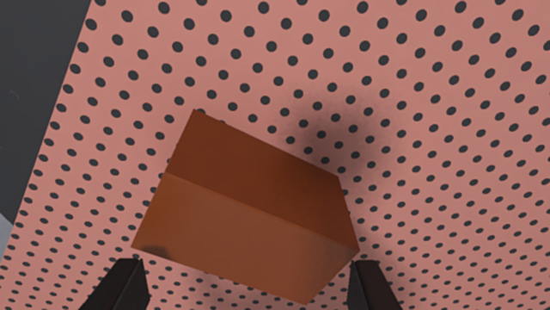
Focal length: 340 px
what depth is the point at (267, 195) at 5.5 inches
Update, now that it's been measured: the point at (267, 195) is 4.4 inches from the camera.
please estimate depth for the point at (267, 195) 4.4 inches
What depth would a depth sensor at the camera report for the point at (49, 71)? 4.9 inches
